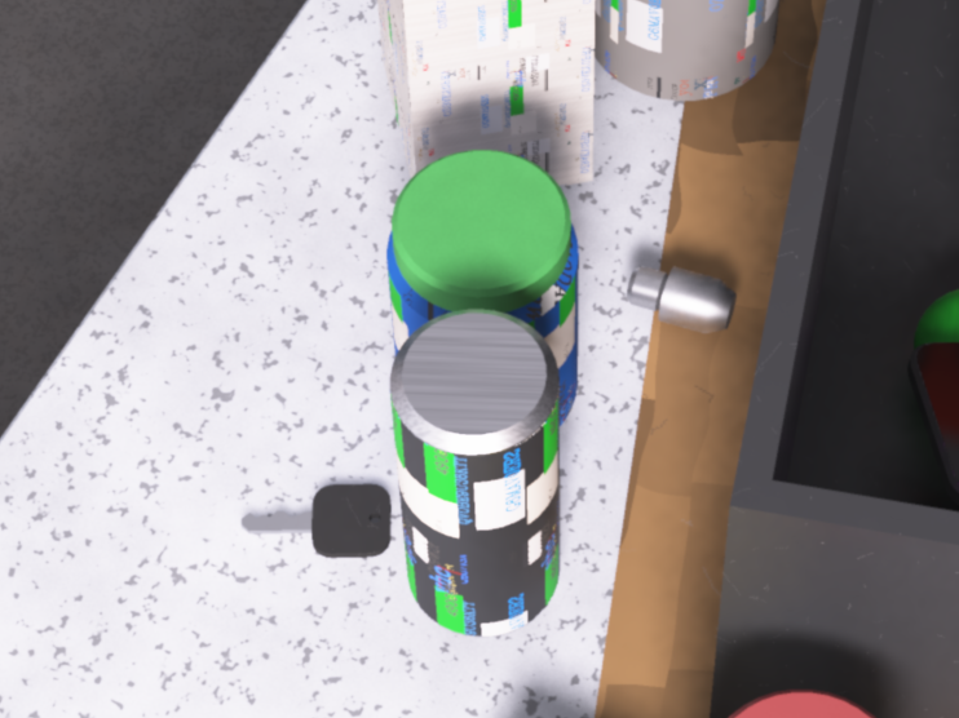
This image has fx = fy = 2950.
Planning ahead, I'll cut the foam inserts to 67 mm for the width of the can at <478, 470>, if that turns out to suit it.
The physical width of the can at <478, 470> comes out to 51 mm.
